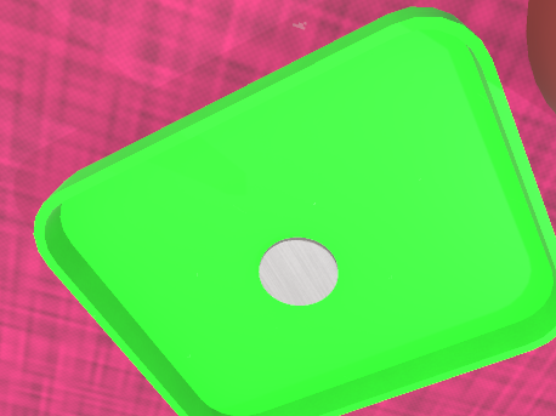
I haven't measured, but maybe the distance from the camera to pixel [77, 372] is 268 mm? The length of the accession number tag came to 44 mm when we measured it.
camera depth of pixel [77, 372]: 209 mm
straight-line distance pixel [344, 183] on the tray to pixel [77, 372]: 120 mm
